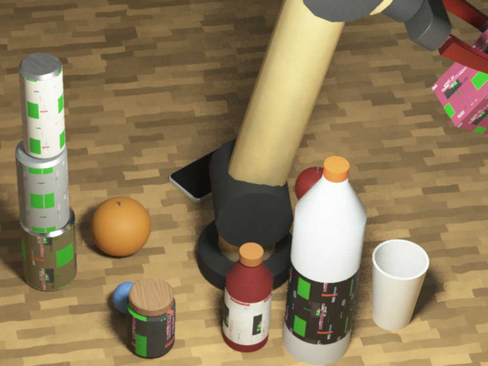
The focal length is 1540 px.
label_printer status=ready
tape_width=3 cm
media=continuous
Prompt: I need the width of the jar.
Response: 6 cm

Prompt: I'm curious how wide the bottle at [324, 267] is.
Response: 9 cm

